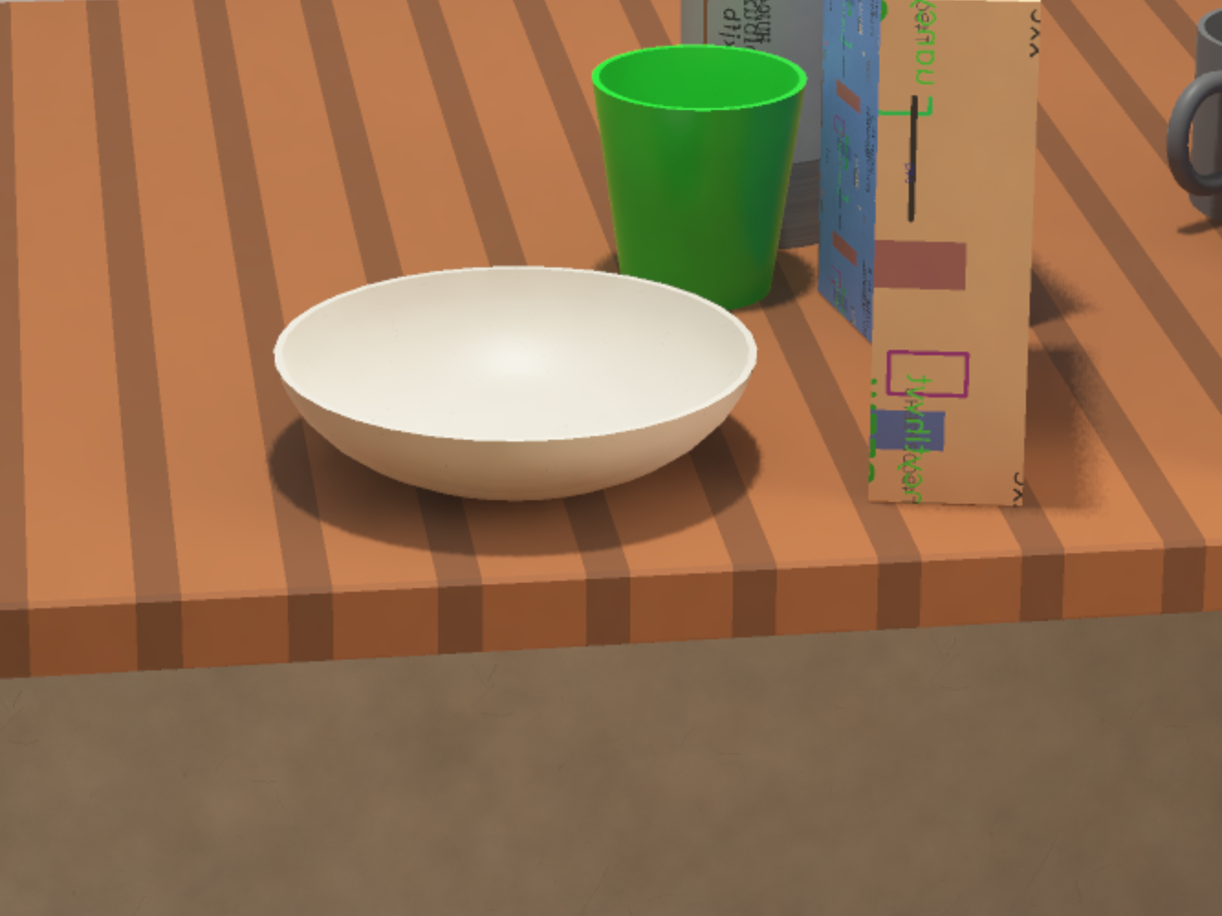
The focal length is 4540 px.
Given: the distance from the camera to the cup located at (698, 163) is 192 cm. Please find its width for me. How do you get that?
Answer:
Distance ≈ 192.0 cm (as stated)
Endpoints: (604, 157), (786, 188)
Apparent size = sqrt((786 - 604)^2 + (188 - 157)^2) = 185 px
Actual size = distance * apparent size / focal length = 192.0 * 185 / 4540 = 7.8 cm
